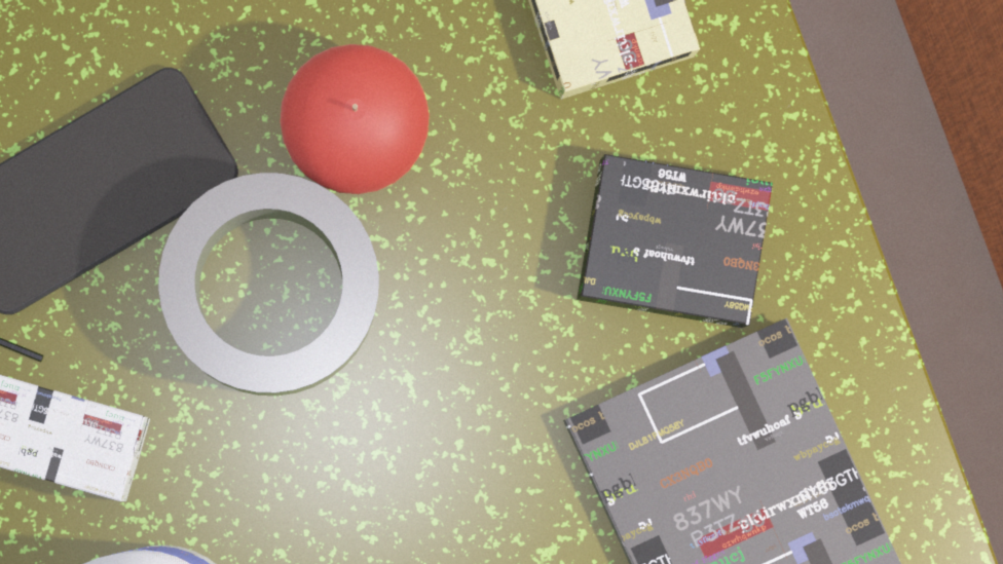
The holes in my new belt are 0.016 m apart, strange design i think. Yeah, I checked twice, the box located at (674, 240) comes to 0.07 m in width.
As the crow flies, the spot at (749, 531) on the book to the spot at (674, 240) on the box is 0.12 m.
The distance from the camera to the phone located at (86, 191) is 1.1 m.
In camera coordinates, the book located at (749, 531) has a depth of 1.09 m.
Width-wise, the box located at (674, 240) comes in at 0.07 m.
